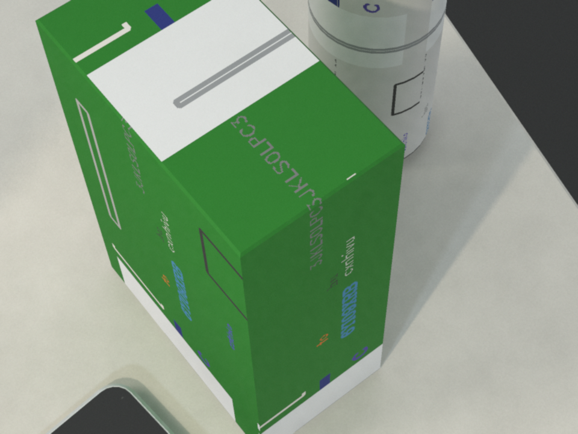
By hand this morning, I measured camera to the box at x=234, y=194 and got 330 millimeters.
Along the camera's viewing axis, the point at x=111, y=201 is 422 millimeters out.
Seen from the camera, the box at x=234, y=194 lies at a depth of 330 millimeters.
